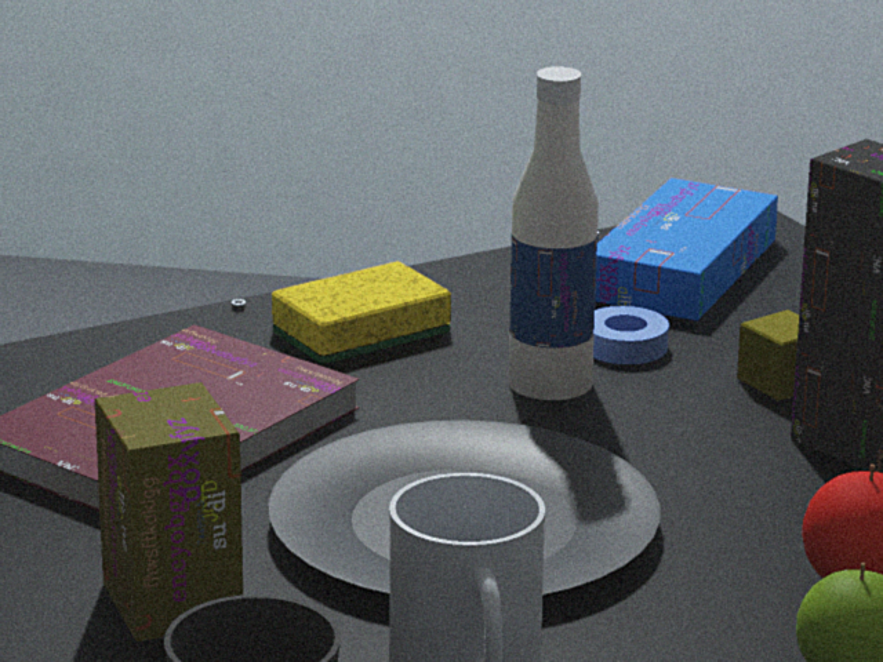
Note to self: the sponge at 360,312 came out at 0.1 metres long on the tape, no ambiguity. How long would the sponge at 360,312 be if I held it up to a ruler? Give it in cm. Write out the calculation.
Physical size: about 10.0 cm (as stated)
Answer: 10.0 cm
